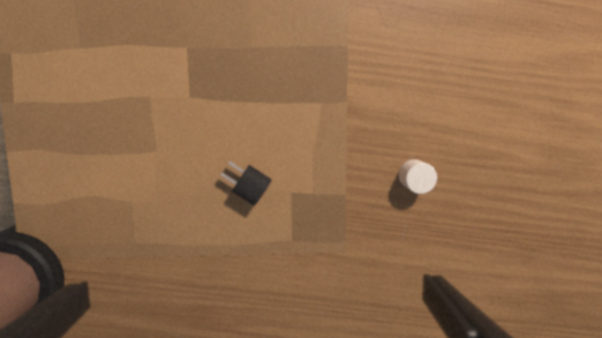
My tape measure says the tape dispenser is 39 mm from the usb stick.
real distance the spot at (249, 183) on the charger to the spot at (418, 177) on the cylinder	150 mm
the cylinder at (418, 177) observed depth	365 mm
